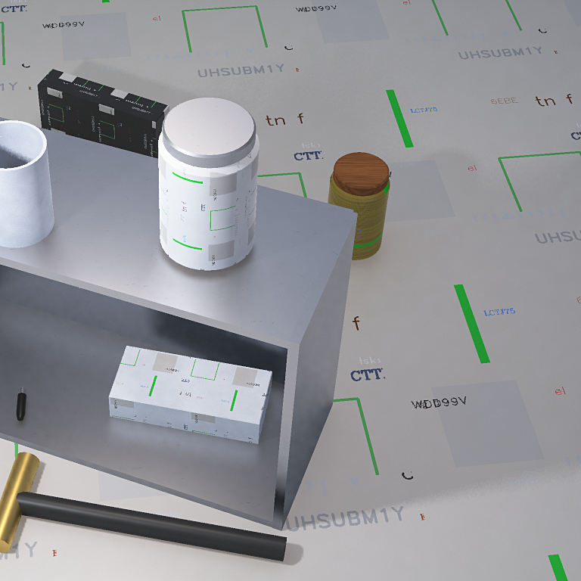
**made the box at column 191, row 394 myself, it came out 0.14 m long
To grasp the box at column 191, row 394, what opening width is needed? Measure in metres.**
0.07

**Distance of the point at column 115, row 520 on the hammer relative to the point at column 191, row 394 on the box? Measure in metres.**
0.14

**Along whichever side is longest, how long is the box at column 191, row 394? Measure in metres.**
0.14

